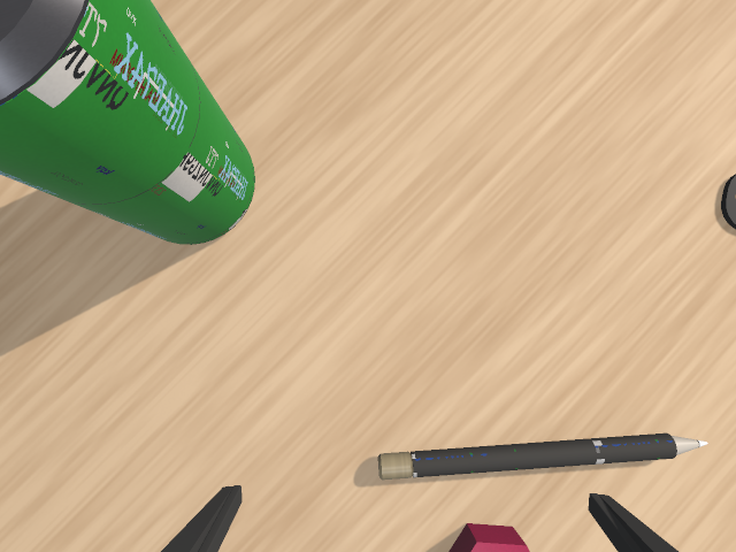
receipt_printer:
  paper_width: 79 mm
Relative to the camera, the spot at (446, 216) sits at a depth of 208 mm.
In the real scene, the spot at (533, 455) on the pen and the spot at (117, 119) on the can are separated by 178 mm, point to point.
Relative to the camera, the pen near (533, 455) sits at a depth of 191 mm.
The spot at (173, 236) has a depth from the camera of 179 mm.
